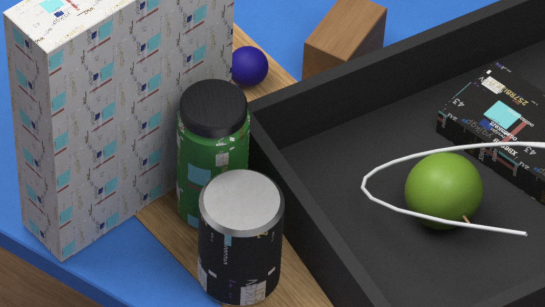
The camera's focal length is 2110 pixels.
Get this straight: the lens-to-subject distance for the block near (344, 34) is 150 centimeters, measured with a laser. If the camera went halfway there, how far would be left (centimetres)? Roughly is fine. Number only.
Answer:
75
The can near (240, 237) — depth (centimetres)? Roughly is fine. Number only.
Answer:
134
